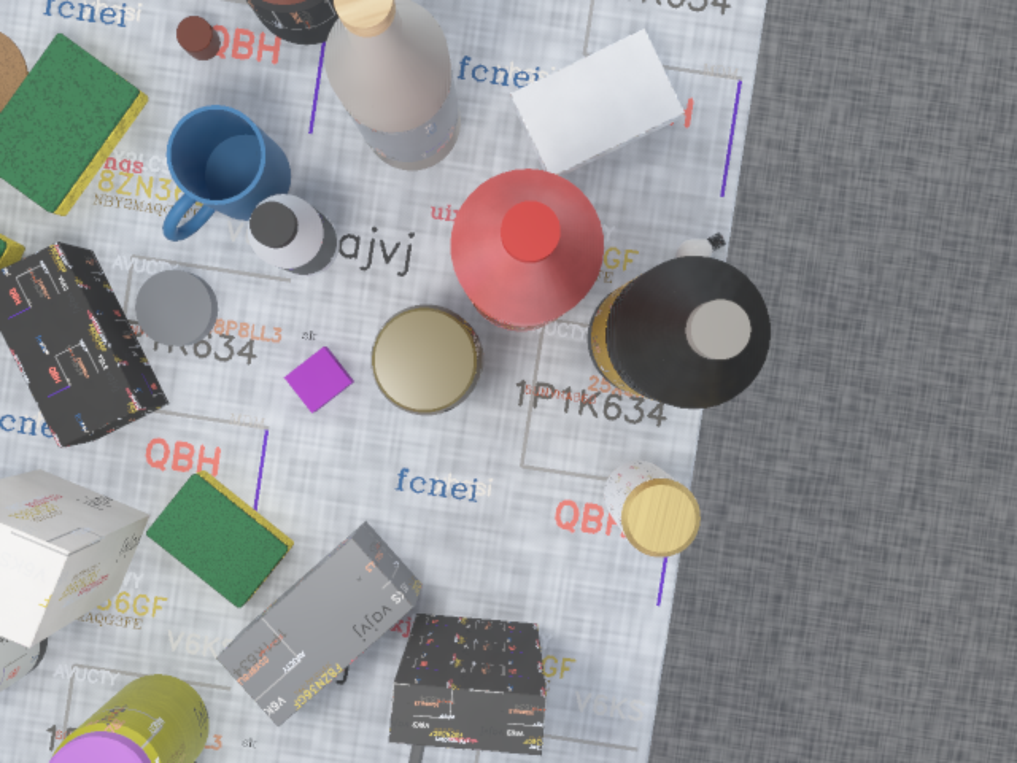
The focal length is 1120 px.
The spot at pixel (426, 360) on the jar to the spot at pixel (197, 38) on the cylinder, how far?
12 inches
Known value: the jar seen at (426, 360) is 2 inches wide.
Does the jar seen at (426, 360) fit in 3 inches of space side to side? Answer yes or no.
Yes
